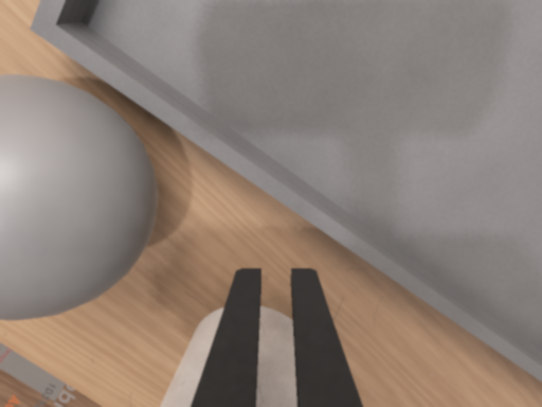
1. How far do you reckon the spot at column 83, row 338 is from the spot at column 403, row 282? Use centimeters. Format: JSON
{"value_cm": 12.8}
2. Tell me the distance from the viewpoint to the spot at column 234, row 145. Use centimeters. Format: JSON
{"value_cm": 10.1}
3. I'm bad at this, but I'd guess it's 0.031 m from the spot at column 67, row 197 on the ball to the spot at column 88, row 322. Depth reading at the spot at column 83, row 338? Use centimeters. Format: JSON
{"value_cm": 15.8}
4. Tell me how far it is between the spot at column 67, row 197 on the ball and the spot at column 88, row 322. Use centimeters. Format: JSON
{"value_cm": 10.1}
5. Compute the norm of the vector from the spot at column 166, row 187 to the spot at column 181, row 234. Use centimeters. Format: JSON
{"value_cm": 1.8}
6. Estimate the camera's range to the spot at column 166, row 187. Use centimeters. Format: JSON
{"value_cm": 12.2}
